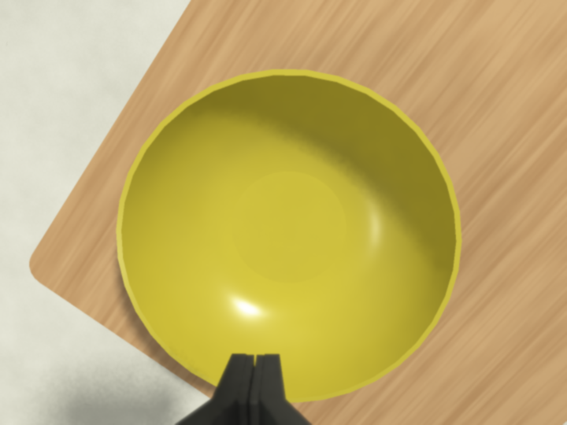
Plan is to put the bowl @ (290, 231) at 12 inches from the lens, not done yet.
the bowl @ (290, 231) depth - 10.6 inches
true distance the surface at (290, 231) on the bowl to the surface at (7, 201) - 8.1 inches
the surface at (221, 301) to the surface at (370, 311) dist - 4 inches
